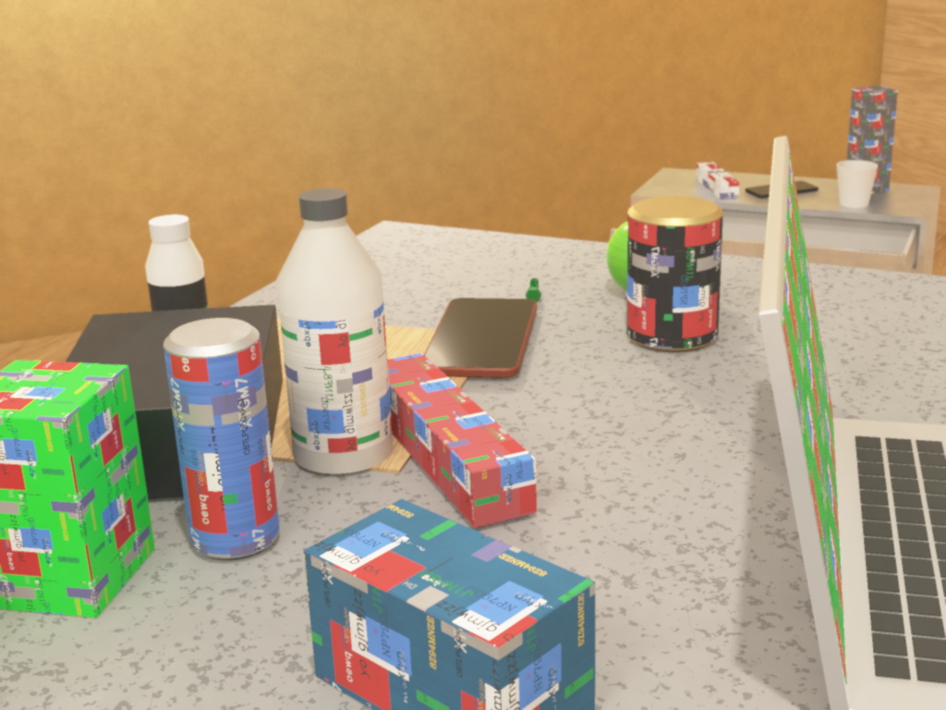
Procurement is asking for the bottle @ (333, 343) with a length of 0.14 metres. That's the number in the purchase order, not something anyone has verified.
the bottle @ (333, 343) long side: 0.185 metres
